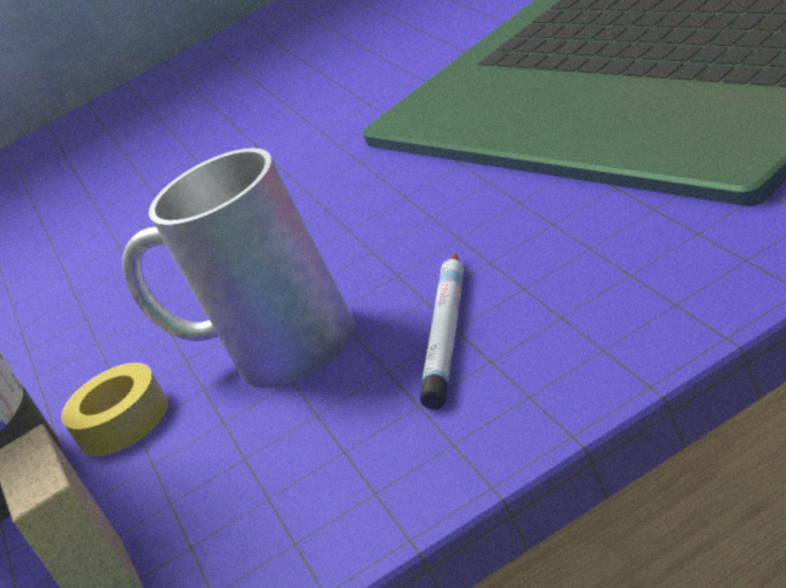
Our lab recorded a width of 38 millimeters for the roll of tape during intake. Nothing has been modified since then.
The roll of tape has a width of 38 millimeters.
